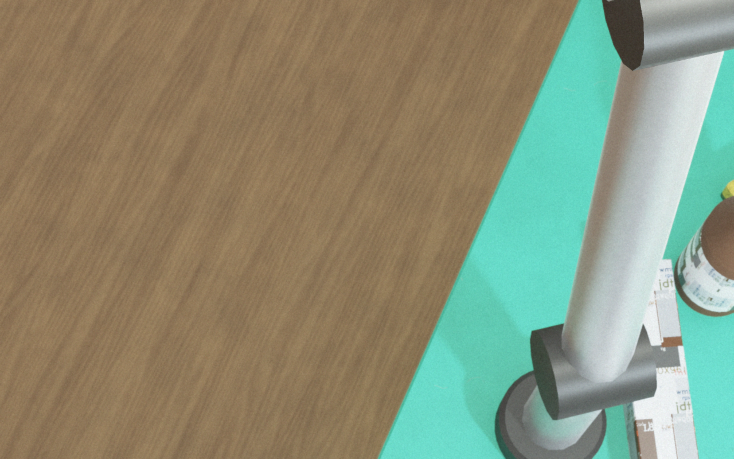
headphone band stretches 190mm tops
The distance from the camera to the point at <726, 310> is 1413mm.
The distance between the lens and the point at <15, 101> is 2368mm.
